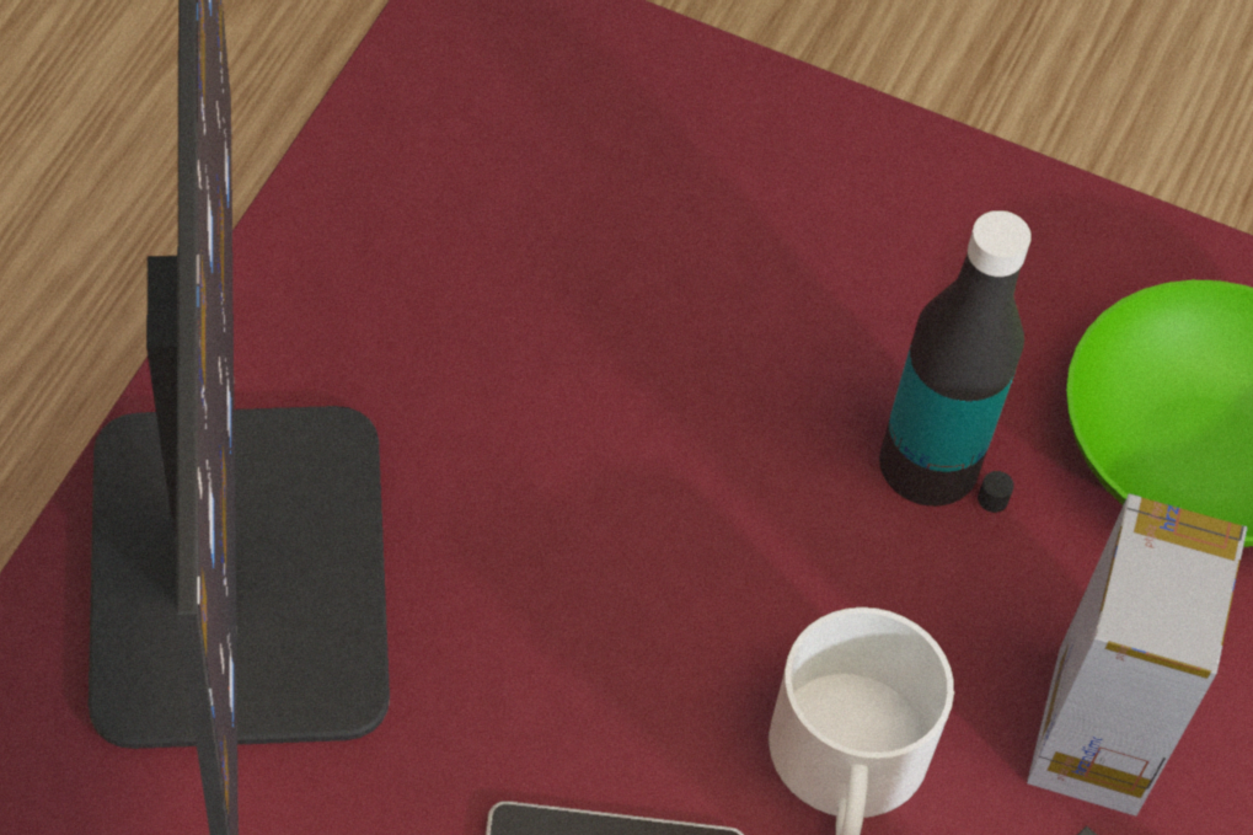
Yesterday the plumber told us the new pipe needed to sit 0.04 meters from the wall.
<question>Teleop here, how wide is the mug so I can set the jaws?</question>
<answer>About 0.11 meters.</answer>
